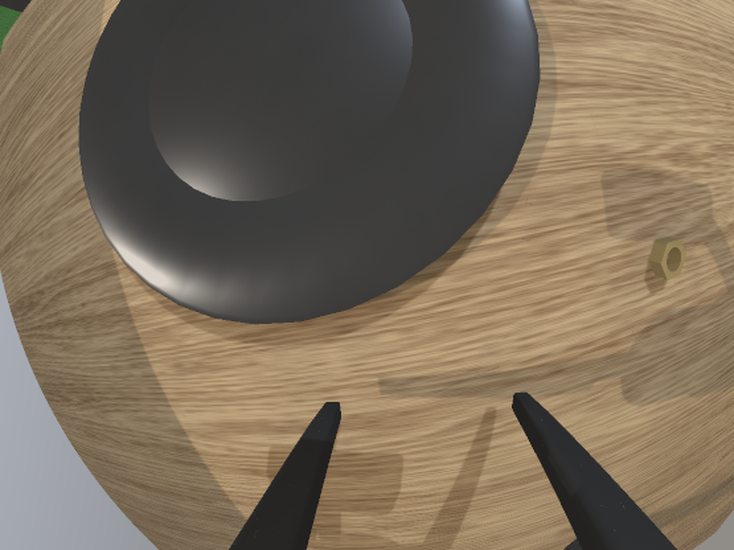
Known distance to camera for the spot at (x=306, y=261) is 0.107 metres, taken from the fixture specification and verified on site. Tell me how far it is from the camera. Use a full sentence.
Measured from the camera, the spot at (x=306, y=261) is 0.107 metres away.
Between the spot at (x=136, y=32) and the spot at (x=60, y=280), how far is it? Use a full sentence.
From the spot at (x=60, y=280) to the spot at (x=136, y=32) it is 0.158 metres.
